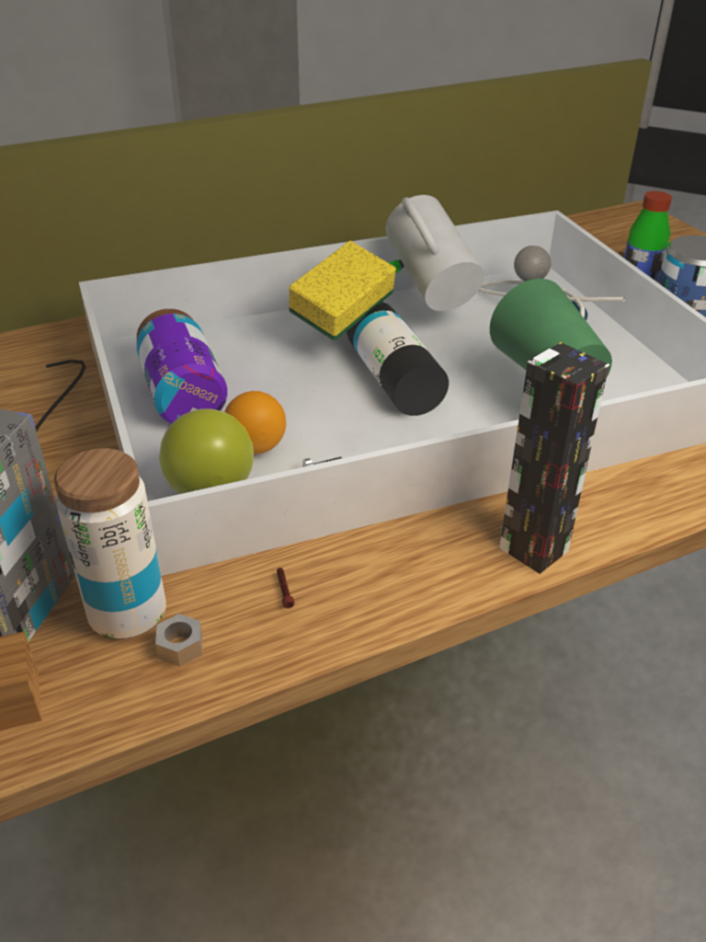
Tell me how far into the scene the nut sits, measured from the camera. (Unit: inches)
About 25.1 inches.
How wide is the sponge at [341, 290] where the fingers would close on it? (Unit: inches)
About 2.9 inches.
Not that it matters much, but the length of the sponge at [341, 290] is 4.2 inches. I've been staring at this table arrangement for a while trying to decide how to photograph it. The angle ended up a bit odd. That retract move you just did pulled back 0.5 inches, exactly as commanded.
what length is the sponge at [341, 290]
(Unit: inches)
4.2 inches.
